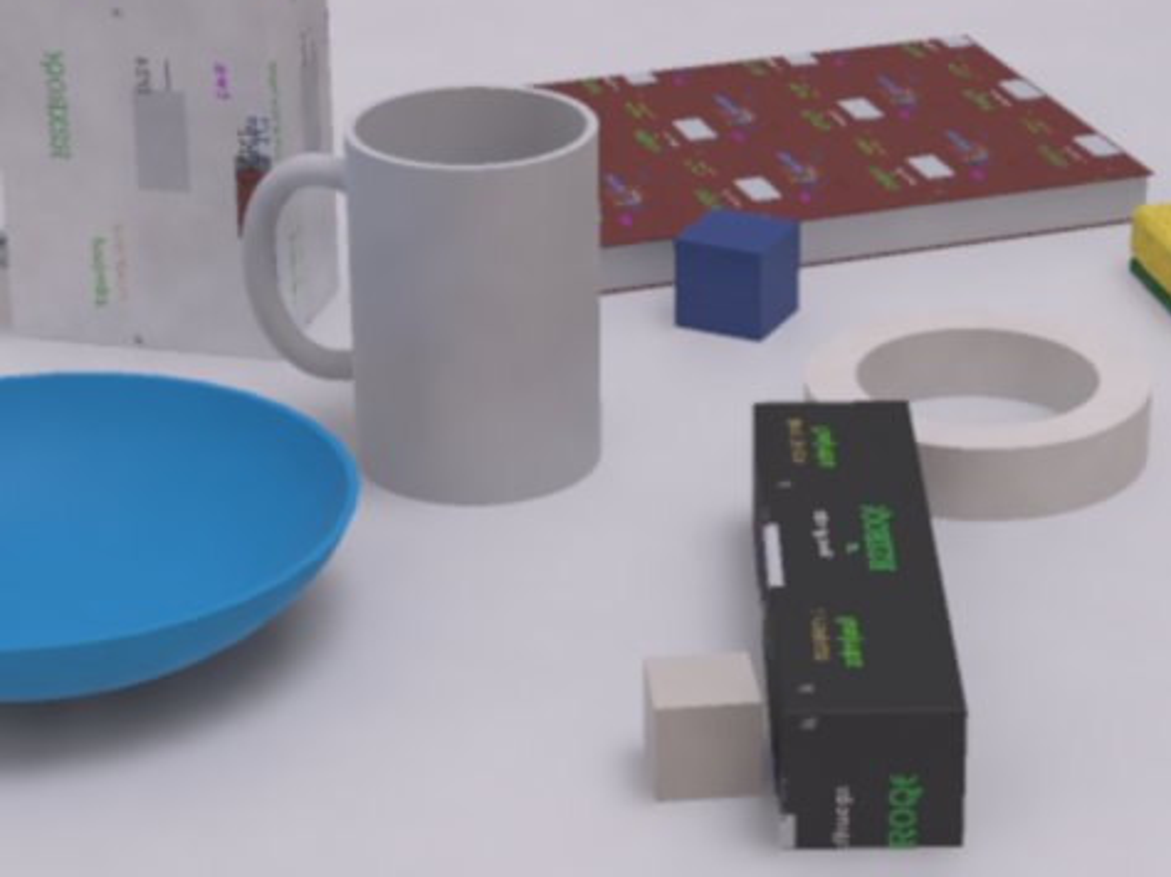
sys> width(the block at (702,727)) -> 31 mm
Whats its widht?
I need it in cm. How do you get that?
Physical size = 3.1 cm, as given
No estimate is needed, so the answer is 3.1 cm.
